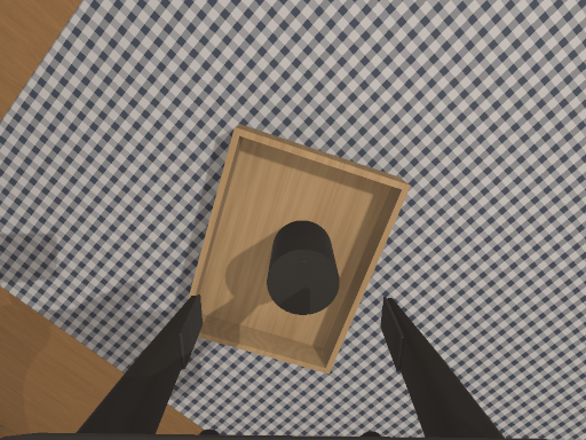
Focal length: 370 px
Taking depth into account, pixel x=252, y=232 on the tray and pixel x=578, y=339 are 10.5 inches apart.
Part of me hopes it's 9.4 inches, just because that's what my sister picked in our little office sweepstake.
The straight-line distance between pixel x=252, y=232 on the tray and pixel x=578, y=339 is 10.5 inches.
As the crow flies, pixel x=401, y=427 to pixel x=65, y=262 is 12 inches.
